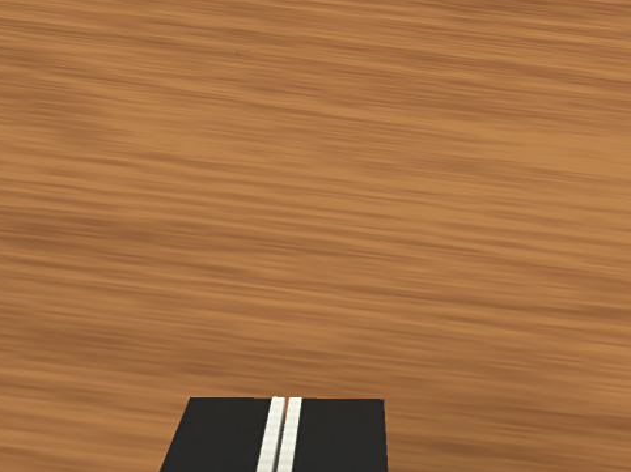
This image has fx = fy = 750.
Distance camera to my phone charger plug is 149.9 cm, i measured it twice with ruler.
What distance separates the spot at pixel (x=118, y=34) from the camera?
18.7 cm.
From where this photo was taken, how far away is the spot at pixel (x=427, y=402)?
13.6 cm.
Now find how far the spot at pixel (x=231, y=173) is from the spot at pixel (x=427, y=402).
6.5 cm.
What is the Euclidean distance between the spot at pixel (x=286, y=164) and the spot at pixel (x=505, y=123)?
5.3 cm.
